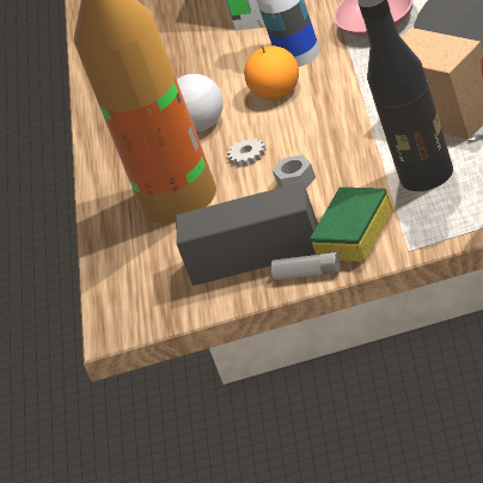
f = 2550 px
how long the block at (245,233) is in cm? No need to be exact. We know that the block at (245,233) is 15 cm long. 15 cm.
